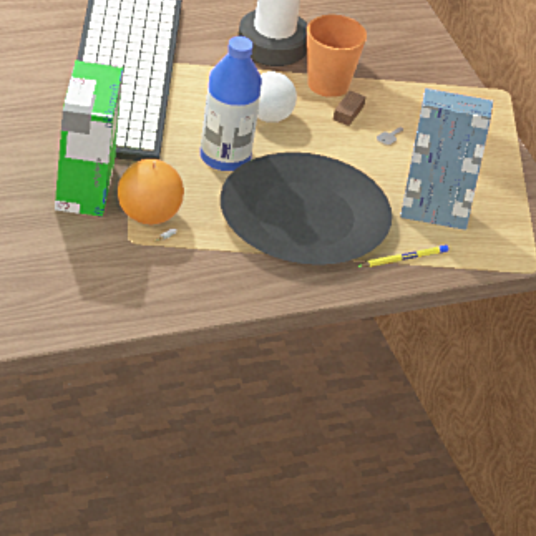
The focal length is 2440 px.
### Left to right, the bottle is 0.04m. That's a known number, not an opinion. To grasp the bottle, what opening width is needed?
0.04m

